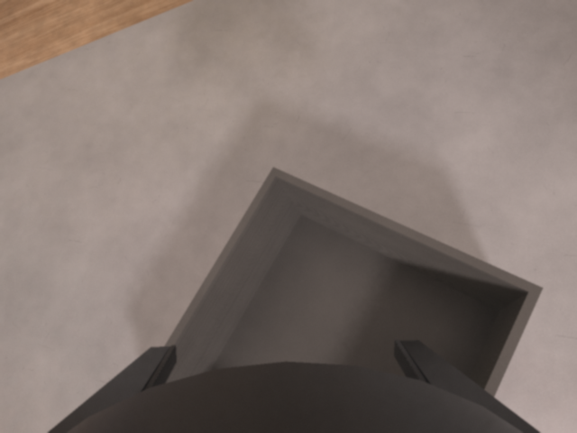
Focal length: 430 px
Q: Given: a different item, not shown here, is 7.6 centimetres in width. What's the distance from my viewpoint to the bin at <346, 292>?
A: 26.9 centimetres
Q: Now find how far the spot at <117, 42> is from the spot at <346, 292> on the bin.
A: 32.1 centimetres
